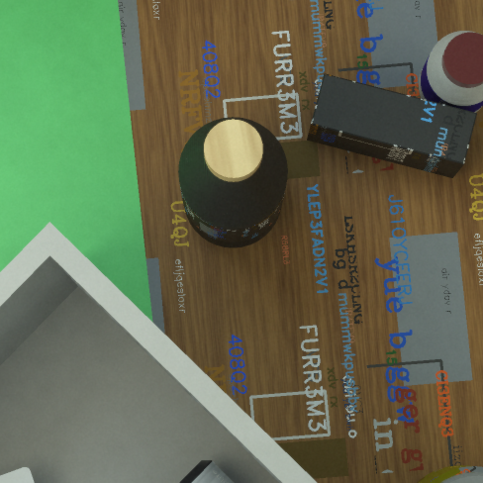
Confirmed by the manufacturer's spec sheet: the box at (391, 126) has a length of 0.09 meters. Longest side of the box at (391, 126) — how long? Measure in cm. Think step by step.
True span ≈ 9.0 cm, as given
So the length is 9.0 cm.
